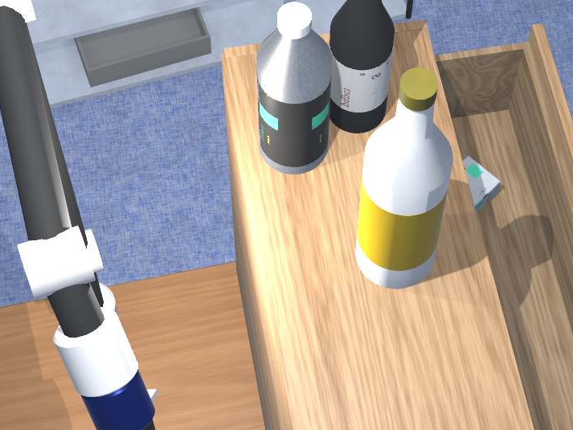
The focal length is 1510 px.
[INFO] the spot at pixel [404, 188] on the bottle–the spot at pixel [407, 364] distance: 21 centimeters
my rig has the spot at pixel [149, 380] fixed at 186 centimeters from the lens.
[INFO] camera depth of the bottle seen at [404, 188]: 121 centimeters
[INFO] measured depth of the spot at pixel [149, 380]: 186 centimeters
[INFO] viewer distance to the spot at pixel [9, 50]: 138 centimeters
